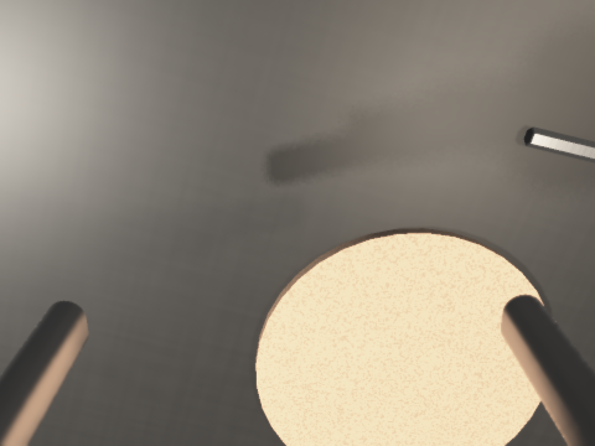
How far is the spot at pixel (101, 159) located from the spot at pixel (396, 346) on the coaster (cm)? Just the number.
10.4

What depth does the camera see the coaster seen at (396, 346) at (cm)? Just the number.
18.9

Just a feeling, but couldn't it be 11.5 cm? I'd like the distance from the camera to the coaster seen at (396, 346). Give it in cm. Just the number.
18.9

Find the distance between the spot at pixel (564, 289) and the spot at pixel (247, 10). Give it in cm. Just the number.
12.5

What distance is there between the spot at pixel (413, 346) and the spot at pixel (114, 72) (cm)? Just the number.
11.8

